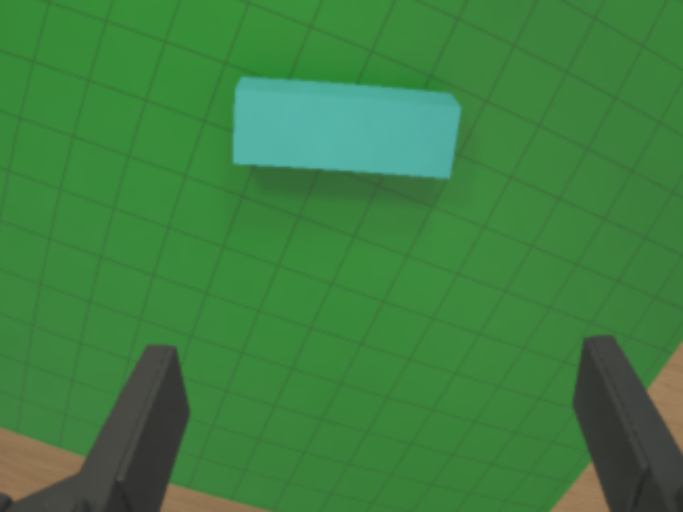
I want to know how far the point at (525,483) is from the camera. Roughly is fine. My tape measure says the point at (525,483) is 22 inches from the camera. Along the camera's viewing axis, the point at (525,483) is 22 inches out.
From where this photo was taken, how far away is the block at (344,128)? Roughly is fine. Relative to the camera, the block at (344,128) sits at a depth of 15 inches.
